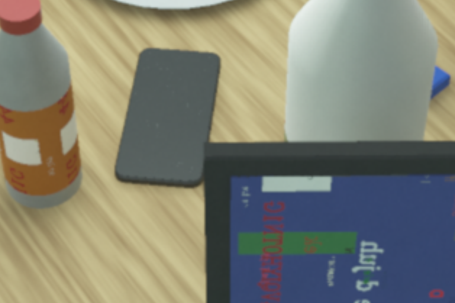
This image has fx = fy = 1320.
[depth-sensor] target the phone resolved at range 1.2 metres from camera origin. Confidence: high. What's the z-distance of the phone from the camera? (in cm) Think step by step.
Depth: about 120.0 cm (as stated)
There's nothing to calculate: the depth is 120.0 cm.
